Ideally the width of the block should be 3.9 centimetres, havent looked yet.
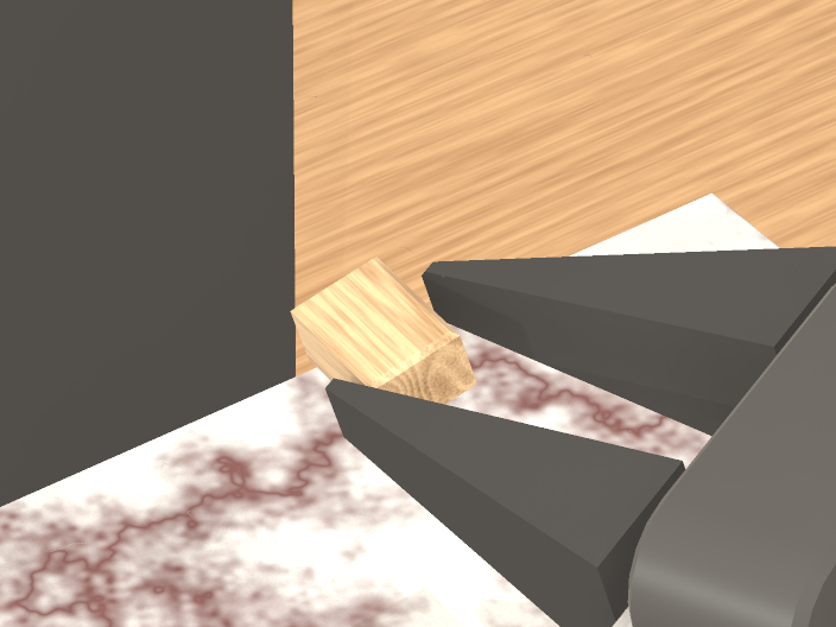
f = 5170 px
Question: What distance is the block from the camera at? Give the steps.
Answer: Actual span ≈ 2.4 cm
Edge pixels: (349, 381), (426, 304)
Apparent span = sqrt((426 - 349)^2 + (381 - 304)^2) = 109 px
Depth = focal length * actual span / apparent span = 5170 * 2.4 / 109 = 113.8 cm
